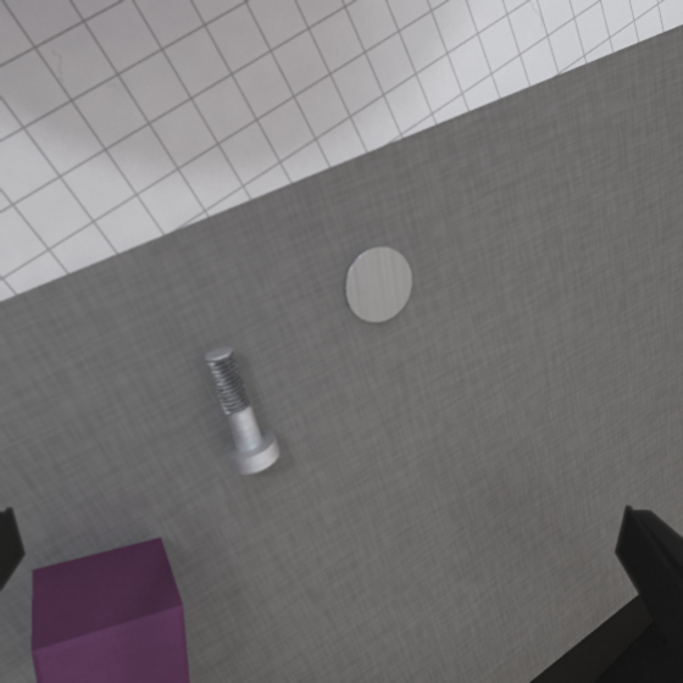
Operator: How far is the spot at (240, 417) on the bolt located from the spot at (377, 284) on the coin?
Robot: approx. 0.059 meters
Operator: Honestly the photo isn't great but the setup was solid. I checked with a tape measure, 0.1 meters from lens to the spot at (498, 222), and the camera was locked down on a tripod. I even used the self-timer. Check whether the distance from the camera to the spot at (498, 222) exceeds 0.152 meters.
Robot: nope
